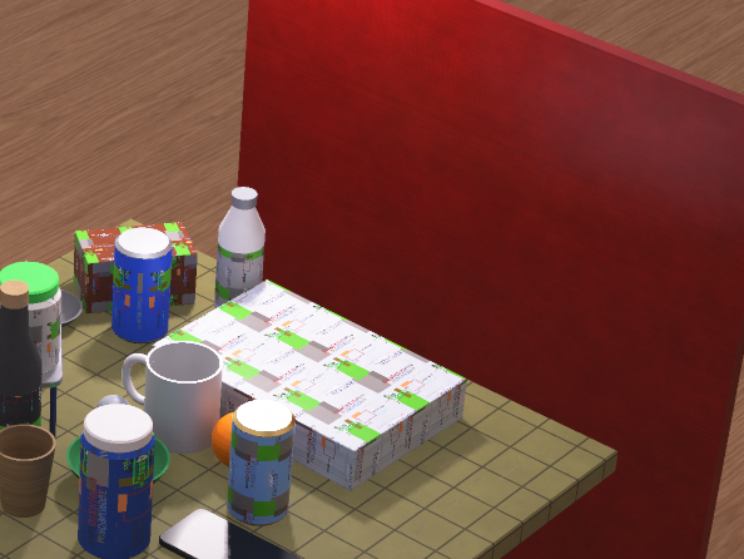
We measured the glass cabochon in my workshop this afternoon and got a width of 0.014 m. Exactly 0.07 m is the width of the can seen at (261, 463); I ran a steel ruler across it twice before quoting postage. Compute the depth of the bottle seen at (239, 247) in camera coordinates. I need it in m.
3.54 m
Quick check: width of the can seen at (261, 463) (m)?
0.07 m
